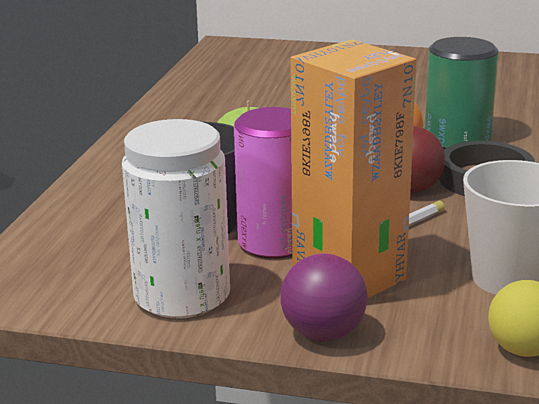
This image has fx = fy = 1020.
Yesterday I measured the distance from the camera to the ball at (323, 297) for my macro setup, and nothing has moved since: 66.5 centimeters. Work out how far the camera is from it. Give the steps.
Distance = 66.5 cm (given)
There's nothing to calculate: the depth is 66.5 cm.
